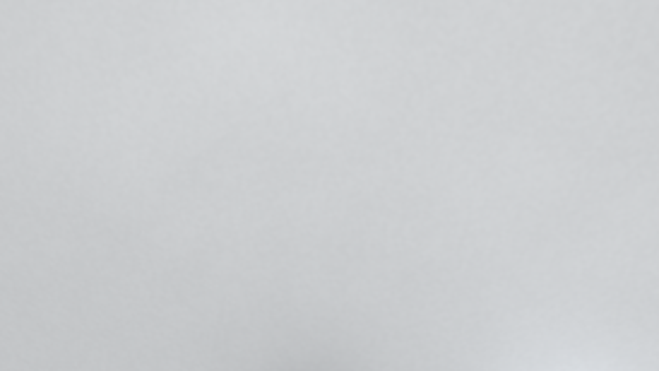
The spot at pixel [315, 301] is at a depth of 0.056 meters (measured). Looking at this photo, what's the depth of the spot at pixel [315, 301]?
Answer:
0.056 meters
